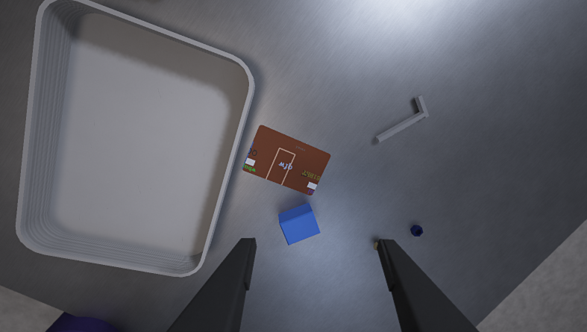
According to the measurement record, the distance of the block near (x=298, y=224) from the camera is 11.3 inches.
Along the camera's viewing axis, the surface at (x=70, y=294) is 12.1 inches out.
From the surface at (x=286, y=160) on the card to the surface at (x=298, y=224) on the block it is 3.1 inches.
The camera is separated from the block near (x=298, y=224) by 11.3 inches.
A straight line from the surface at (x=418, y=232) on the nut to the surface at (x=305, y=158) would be 7.9 inches long.
